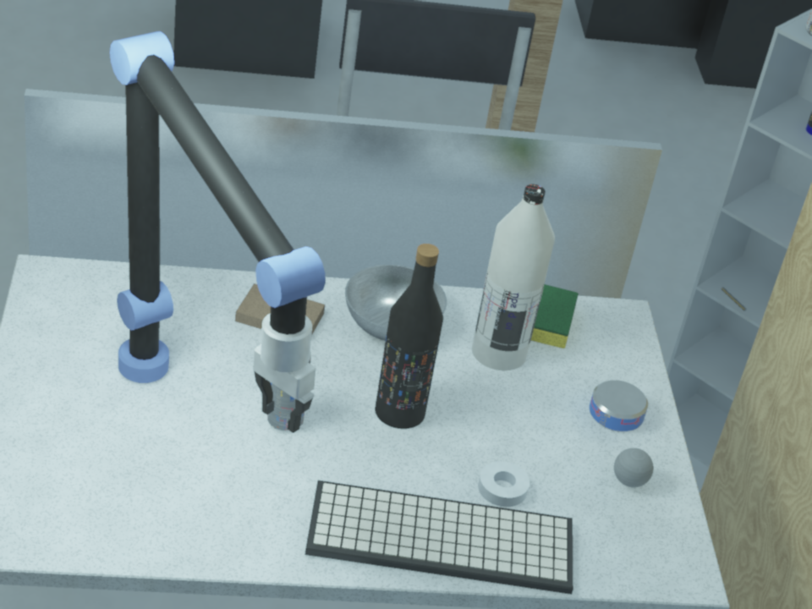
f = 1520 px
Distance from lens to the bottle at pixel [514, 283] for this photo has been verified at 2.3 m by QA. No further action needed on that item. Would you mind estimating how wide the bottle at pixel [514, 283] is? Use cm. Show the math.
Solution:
Distance from the camera = 230.0 cm (given)
Edge pixels: (487, 271), (544, 283)
Apparent size = sqrt((544 - 487)^2 + (283 - 271)^2) = 58 px
Physical size = distance from the camera * apparent size / focal length = 230.0 * 58 / 1520 = 8.8 cm
